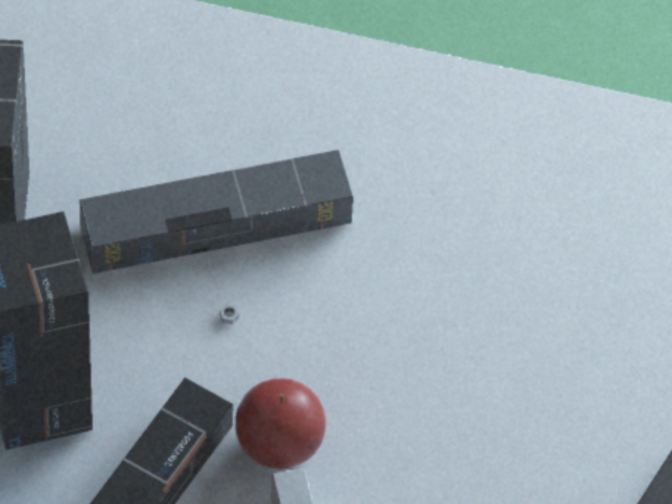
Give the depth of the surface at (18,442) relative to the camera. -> 3.05 metres
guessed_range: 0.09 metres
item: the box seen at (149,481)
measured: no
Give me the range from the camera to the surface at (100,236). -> 3.11 metres
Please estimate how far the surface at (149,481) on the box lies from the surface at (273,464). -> 0.09 metres
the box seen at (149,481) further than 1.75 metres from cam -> yes
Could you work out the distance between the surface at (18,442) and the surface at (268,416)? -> 0.19 metres
